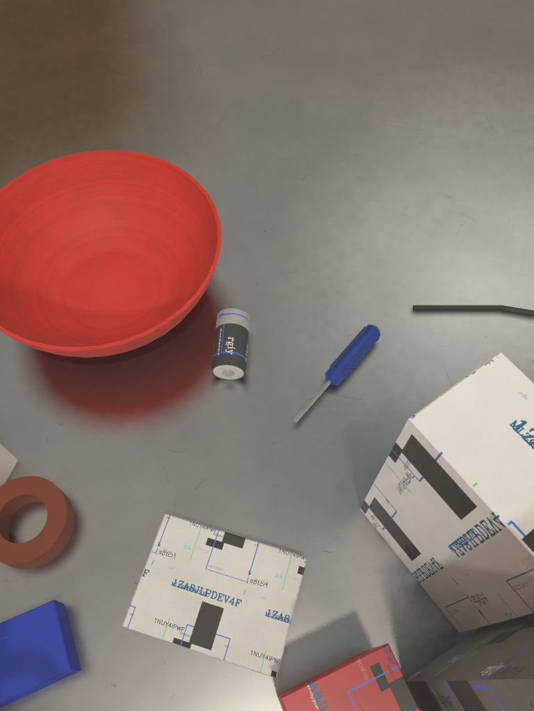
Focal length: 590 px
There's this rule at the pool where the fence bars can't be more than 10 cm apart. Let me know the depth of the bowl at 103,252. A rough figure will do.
It's roughly 52 cm from the lens.

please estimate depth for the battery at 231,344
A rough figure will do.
45 cm.

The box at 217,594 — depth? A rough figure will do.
Roughly 36 cm.

